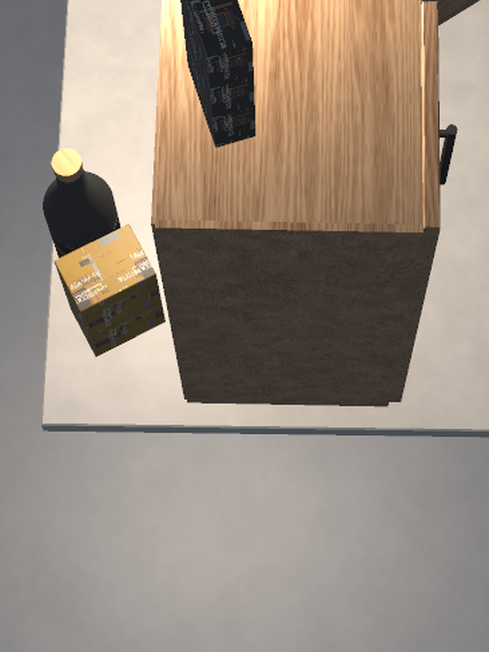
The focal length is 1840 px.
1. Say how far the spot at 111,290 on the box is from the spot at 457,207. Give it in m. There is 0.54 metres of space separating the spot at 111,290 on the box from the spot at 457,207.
0.54 metres
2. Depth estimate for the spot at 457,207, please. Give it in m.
2.57 metres
